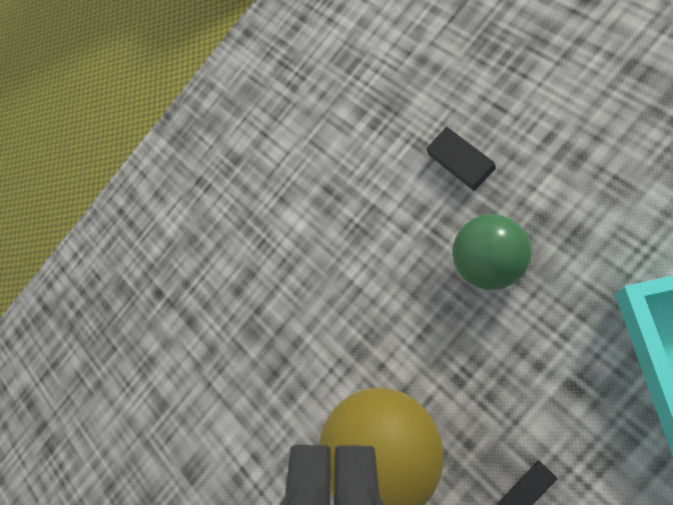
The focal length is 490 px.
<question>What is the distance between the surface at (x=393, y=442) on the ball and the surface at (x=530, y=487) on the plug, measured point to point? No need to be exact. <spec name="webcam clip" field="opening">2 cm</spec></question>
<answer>9 cm</answer>
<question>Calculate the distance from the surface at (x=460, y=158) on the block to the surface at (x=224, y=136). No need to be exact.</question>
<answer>19 cm</answer>
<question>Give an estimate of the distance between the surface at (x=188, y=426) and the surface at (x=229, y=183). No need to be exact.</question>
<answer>18 cm</answer>
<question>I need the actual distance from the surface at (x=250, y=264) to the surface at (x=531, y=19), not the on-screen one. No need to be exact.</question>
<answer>25 cm</answer>
